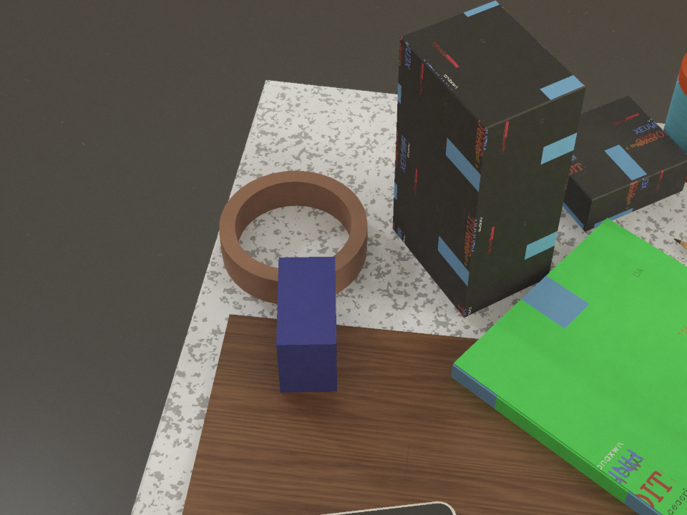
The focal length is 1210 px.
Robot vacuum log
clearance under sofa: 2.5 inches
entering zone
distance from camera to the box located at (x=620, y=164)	31.8 inches
